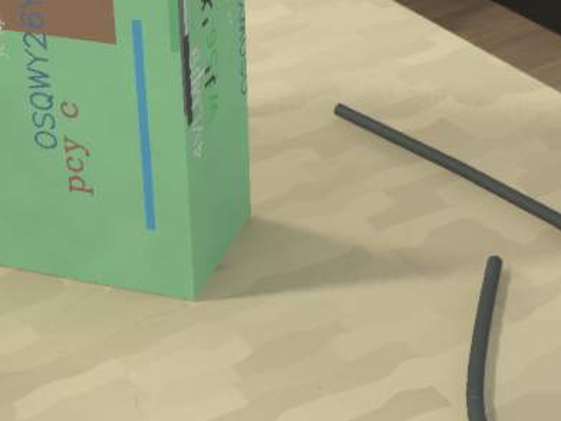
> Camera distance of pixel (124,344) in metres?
0.506
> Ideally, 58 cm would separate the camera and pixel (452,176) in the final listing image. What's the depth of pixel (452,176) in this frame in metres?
0.597
